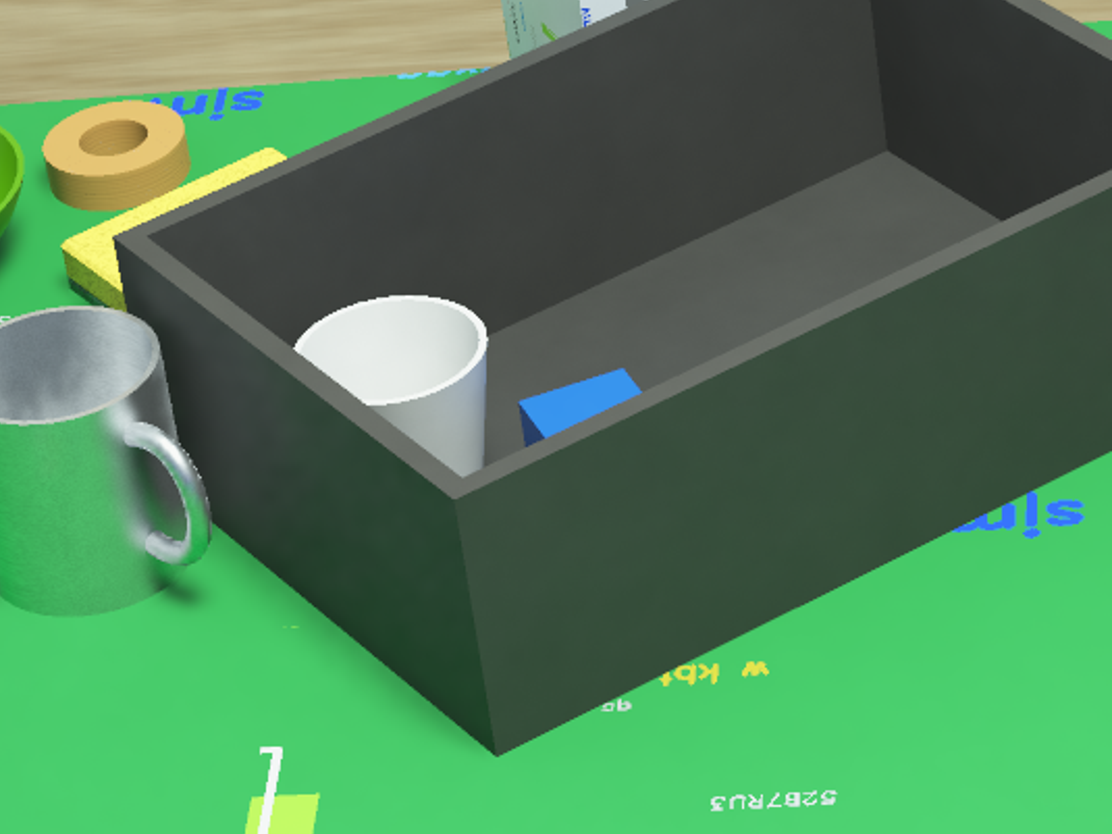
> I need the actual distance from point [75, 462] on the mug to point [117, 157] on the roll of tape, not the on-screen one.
0.34 metres
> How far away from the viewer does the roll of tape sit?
2.59 metres
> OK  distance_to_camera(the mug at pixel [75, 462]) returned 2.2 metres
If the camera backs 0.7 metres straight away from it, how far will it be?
2.9 metres
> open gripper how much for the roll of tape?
0.06 metres
